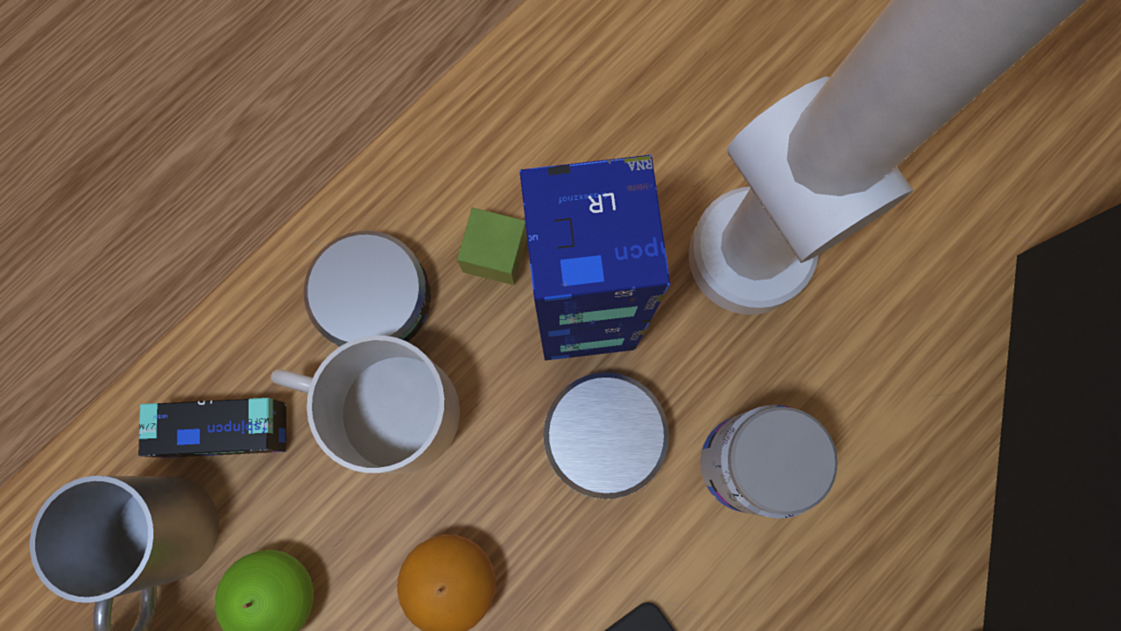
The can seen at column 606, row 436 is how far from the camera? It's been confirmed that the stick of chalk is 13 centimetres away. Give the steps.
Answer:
True size ≈ 8.3 cm
Opposite edges: (550, 407), (661, 463)
Apparent size = √((661 - 550)² + (463 - 407)²) = 124 px
Focal length ≈ 910 px
Depth = focal length × true size / apparent size = 910 × 8.3 / 124 = 60.9 cm
